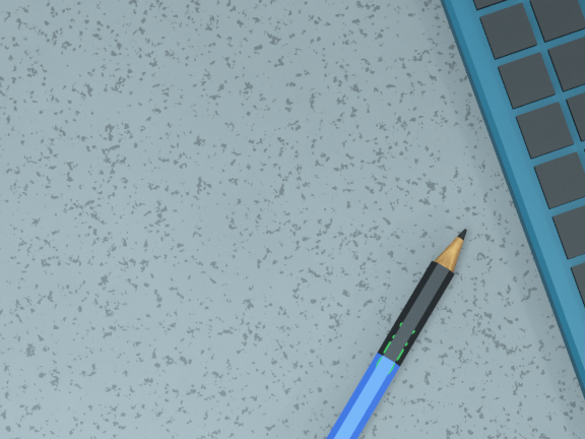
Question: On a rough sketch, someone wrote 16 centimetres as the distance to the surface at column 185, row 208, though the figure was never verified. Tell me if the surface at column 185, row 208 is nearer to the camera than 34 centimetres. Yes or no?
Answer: no

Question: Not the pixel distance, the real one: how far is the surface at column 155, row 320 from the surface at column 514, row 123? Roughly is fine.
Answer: Approximately 15 centimetres.

